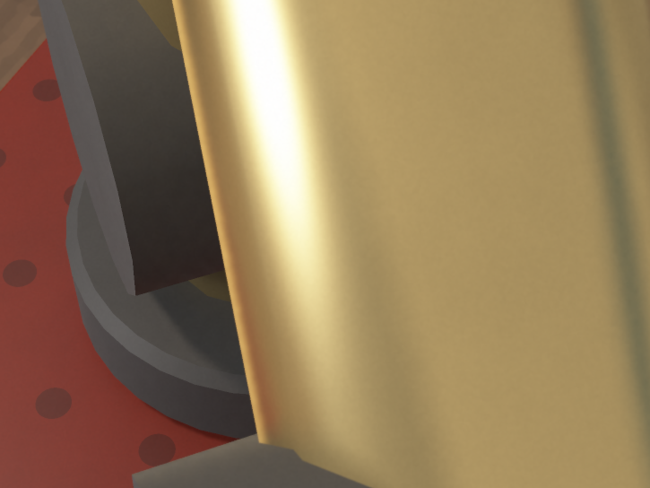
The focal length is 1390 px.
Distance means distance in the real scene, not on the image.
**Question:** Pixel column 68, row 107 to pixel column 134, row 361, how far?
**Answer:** 78 millimeters.

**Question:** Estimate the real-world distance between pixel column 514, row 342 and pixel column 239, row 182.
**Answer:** 48 millimeters.

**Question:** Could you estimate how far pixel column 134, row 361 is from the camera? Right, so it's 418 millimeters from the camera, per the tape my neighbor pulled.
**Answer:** 418 millimeters.

